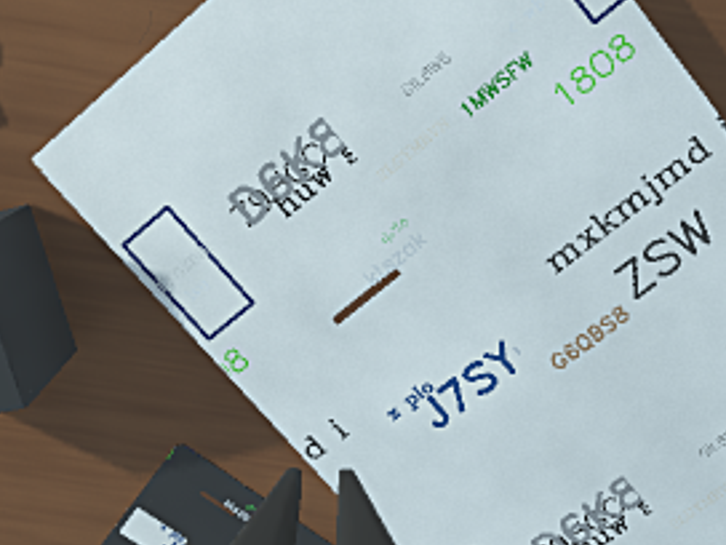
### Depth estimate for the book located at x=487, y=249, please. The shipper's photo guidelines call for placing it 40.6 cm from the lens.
31.1 cm

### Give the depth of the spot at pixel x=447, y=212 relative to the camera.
30.9 cm

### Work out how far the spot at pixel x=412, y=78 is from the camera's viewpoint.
29.9 cm

